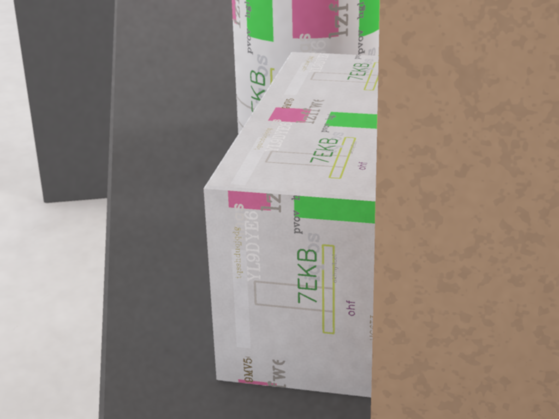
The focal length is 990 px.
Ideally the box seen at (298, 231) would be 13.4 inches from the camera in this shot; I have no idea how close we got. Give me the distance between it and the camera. About 11.7 inches.
